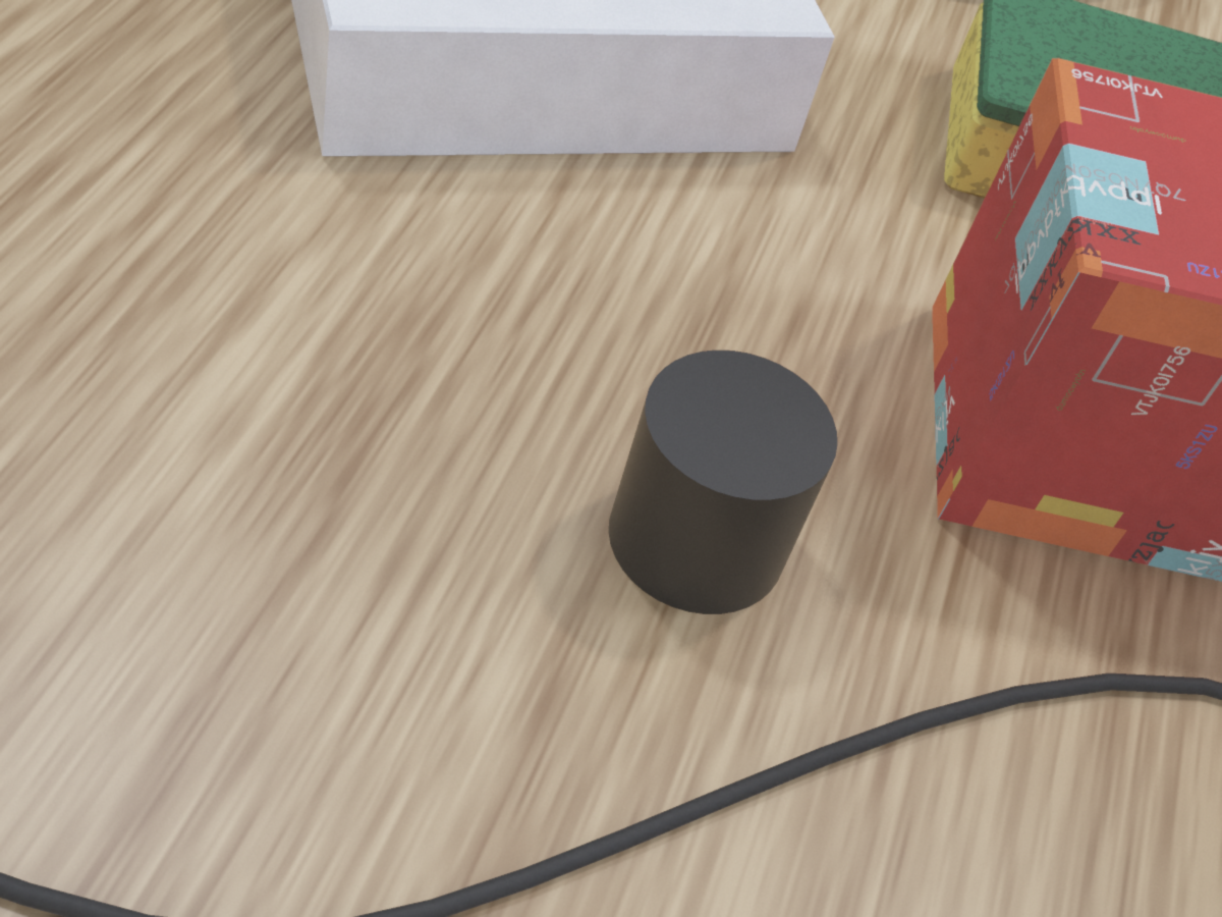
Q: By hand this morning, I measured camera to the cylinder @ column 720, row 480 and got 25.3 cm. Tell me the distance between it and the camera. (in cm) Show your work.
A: Depth = 25.3 cm (as stated)
There's nothing to calculate: the depth is 25.3 cm.
